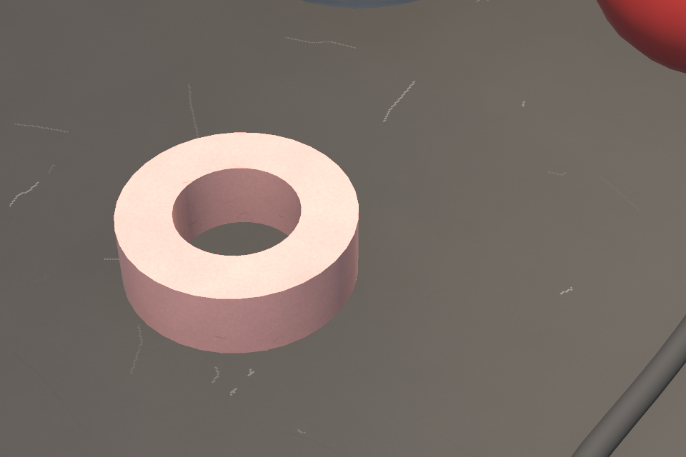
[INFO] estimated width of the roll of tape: 5.8 cm
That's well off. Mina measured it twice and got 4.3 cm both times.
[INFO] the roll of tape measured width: 4.3 cm
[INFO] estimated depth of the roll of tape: 24.2 cm
